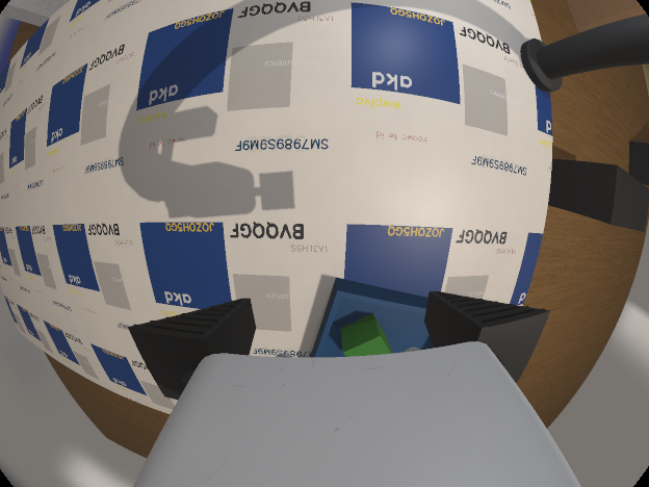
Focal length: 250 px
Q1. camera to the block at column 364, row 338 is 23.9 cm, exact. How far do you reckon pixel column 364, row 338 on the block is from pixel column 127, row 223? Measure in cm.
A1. 31.4 cm

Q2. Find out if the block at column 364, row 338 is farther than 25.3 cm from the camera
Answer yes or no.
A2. No.

